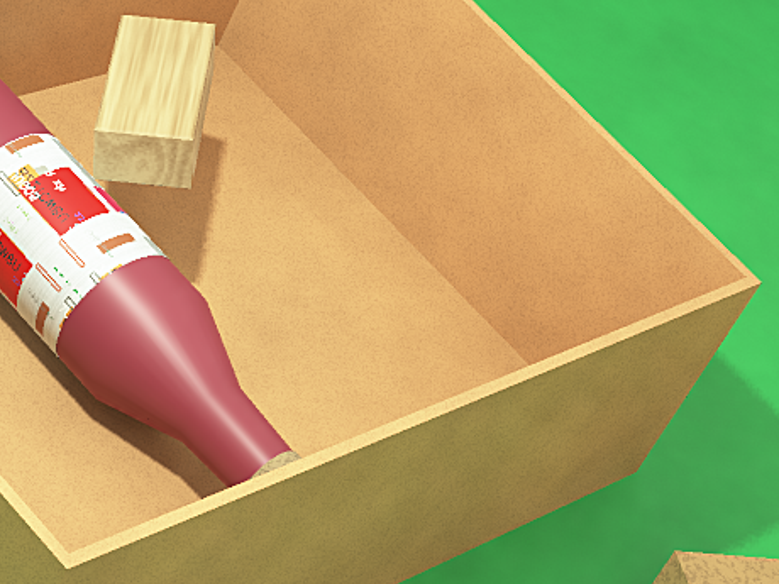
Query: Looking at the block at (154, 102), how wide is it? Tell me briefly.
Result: I'd estimate 0.044 m.
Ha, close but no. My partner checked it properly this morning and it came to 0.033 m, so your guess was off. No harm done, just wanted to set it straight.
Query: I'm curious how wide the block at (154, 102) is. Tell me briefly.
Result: 0.033 m, going by the figure you gave.
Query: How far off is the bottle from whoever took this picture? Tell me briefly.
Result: 0.898 m.
